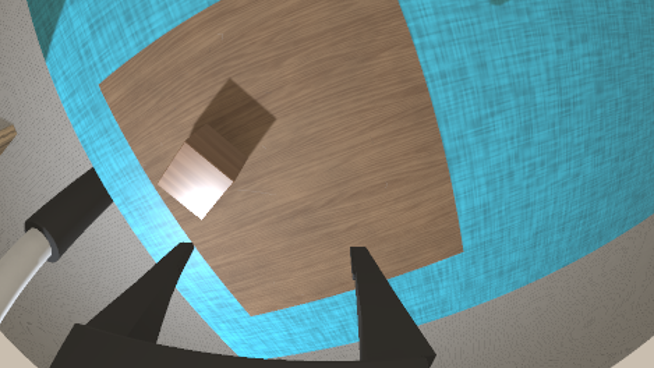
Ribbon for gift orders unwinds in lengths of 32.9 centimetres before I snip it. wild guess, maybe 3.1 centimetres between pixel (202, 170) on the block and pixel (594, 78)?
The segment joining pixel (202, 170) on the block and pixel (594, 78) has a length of 46.7 centimetres.
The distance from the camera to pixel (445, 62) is 27 centimetres.
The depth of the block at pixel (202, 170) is 25.5 centimetres.
